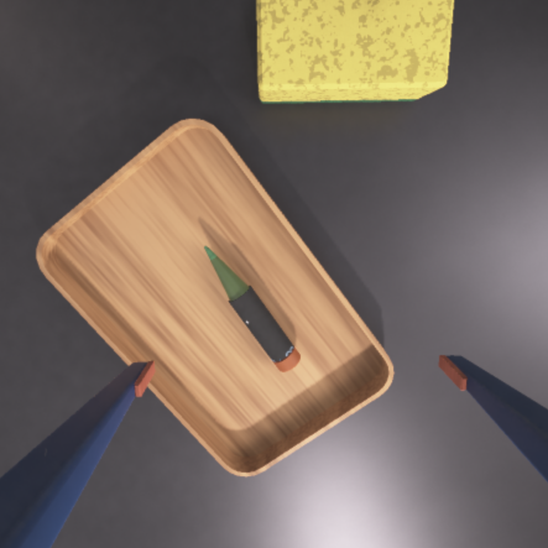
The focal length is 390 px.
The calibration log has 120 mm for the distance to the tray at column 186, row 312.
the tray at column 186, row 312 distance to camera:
120 mm
